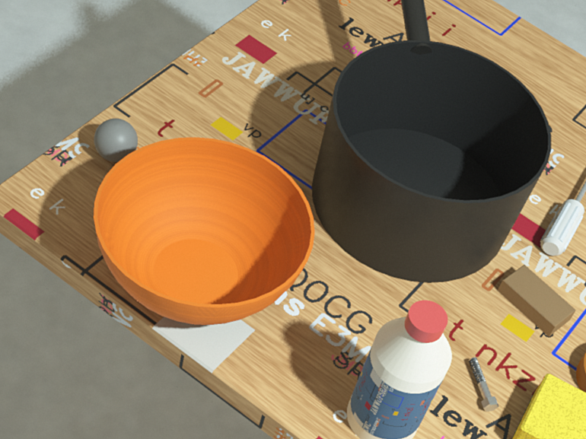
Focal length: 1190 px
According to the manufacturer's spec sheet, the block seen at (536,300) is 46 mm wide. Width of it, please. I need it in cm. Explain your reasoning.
Physical span ≈ 4.6 cm (given)
Answer: 4.6 cm
